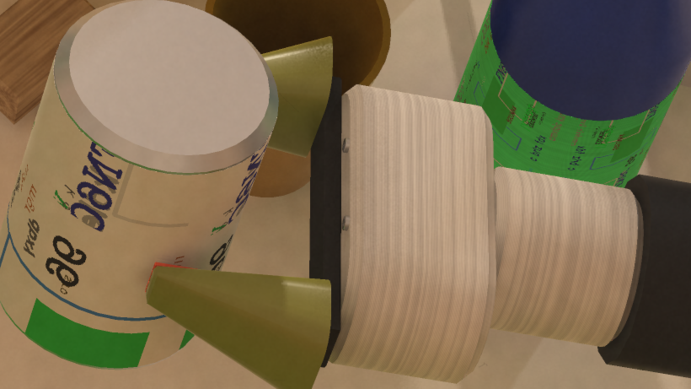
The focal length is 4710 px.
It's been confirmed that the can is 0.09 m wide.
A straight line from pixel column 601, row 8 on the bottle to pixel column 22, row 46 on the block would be 0.34 m long.
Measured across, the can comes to 0.09 m.
